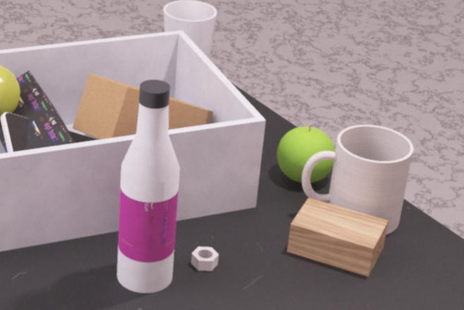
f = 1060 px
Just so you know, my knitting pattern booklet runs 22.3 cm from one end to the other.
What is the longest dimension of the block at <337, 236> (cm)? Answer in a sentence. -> I make the block at <337, 236> about 10.5 cm.
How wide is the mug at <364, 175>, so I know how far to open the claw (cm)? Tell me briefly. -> Close to 10.1 cm.
